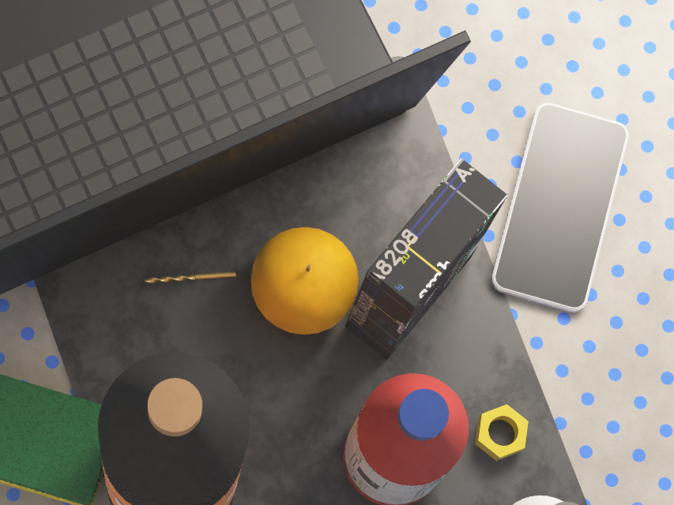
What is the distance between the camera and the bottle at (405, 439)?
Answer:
Around 4.7 feet.
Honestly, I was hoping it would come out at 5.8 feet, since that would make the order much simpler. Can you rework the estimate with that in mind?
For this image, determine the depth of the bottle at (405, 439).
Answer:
Around 4.7 feet.
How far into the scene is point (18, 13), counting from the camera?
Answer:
Around 5.4 feet.
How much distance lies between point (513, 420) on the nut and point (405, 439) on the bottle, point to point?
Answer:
Around 0.6 feet.
